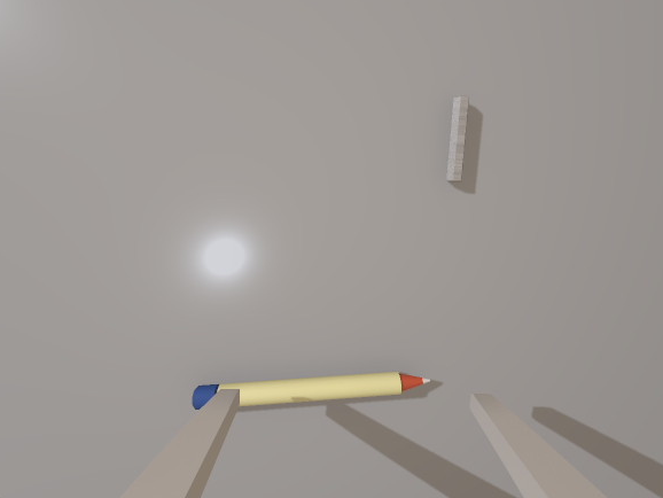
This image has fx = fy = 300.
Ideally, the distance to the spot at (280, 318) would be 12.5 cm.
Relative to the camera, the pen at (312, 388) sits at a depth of 12.4 cm.
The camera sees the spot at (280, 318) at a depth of 12.7 cm.
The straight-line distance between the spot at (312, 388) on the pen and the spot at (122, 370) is 7.9 cm.
